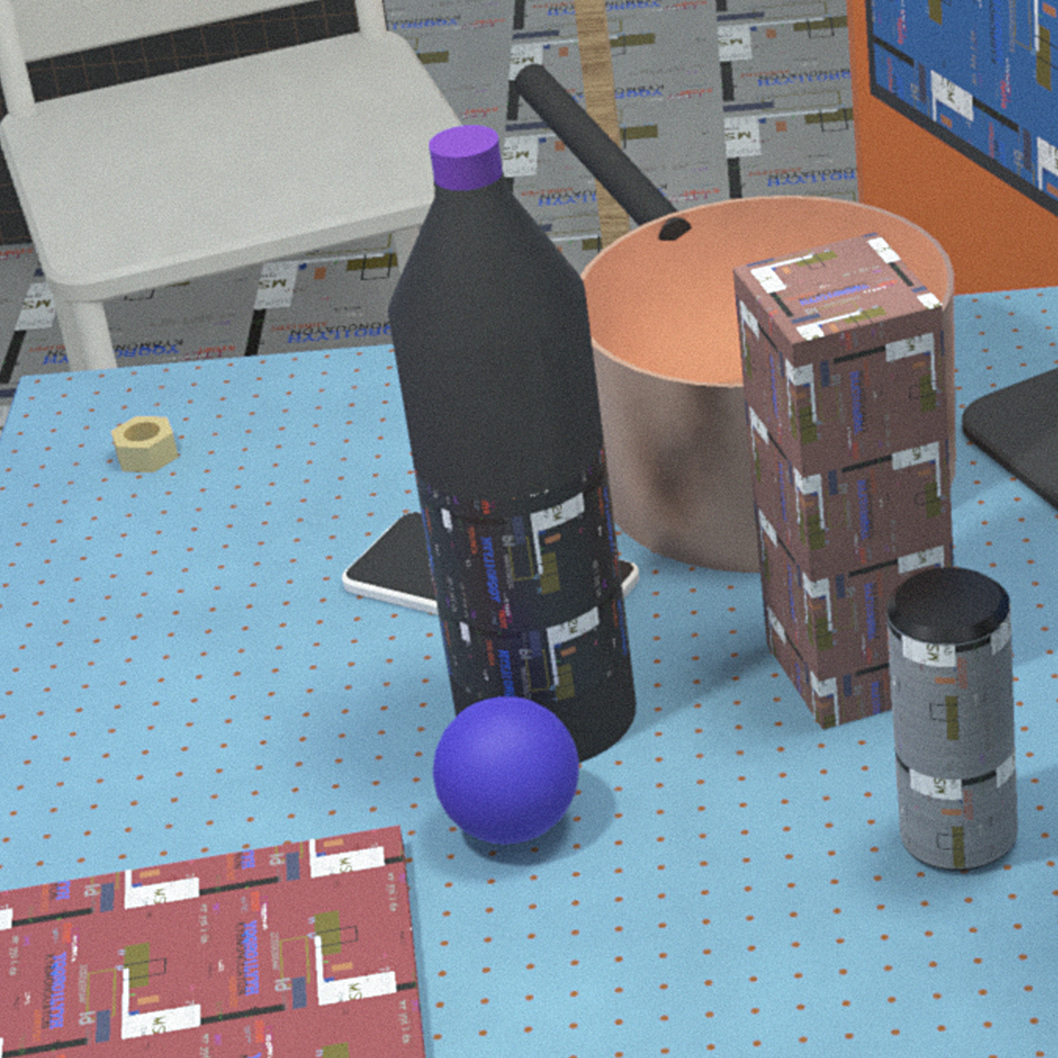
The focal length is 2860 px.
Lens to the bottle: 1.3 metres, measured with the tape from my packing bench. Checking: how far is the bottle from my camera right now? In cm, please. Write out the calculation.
Distance from the camera = 130.0 cm (your figure)
No estimate is needed, so the answer is 130.0 cm.
